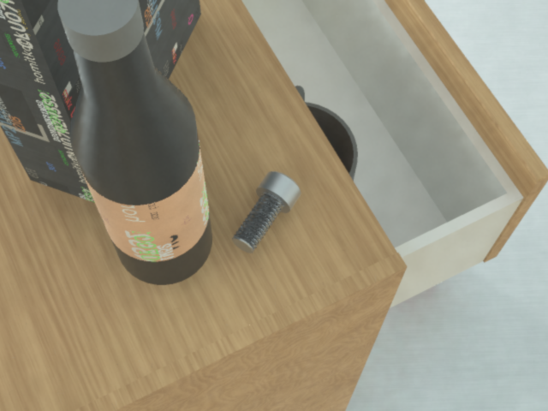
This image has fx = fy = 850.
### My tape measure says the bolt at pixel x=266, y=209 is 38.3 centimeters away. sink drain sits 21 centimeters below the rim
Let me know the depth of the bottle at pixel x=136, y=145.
27.7 centimeters

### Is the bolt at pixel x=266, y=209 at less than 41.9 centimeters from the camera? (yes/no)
yes

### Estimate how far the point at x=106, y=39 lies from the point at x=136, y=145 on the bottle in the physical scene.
5.1 centimeters

